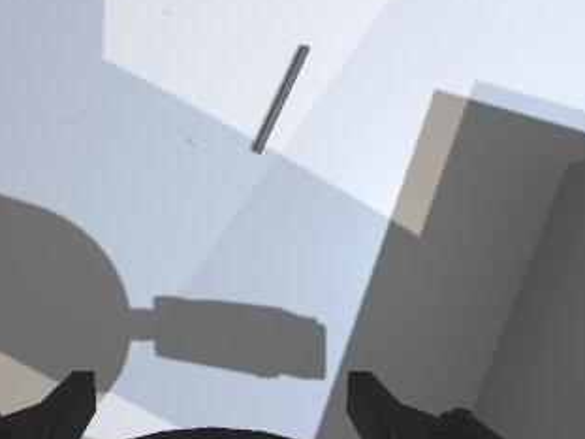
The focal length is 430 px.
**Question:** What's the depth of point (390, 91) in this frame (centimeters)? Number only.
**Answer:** 15.9

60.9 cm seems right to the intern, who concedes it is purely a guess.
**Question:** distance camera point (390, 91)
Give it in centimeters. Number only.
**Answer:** 15.9

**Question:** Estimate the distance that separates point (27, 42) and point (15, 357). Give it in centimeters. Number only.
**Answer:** 11.7

